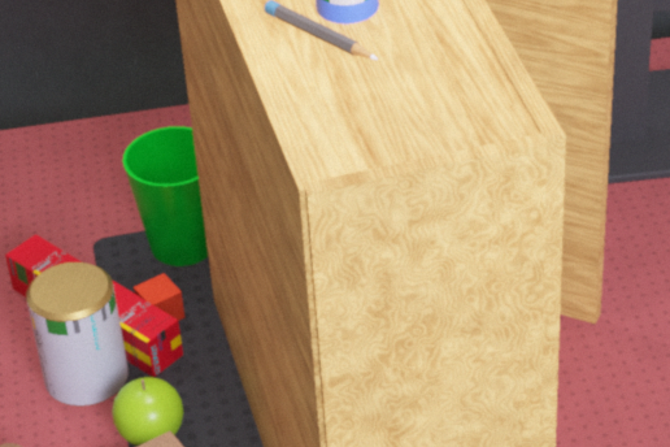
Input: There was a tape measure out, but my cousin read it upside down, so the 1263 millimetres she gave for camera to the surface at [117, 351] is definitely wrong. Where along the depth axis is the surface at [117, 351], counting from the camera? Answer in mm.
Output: 1689 millimetres
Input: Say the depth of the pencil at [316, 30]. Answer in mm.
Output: 1286 millimetres
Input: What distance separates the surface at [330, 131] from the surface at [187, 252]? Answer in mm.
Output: 636 millimetres
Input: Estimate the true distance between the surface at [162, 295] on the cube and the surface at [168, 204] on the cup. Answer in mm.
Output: 84 millimetres
